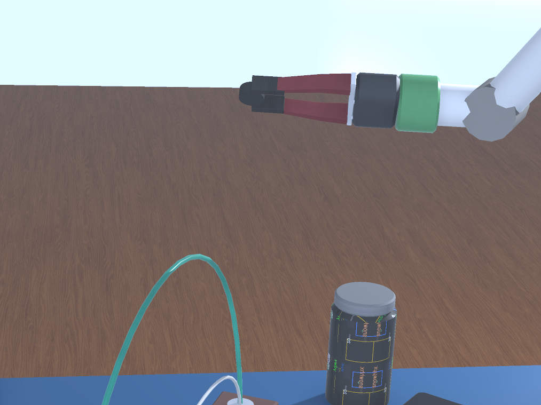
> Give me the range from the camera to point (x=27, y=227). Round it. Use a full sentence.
In camera coordinates, point (x=27, y=227) has a depth of 4 metres.
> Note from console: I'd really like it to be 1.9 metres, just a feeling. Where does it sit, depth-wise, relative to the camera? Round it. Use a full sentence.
Measured from the camera, point (x=27, y=227) is 4 metres away.
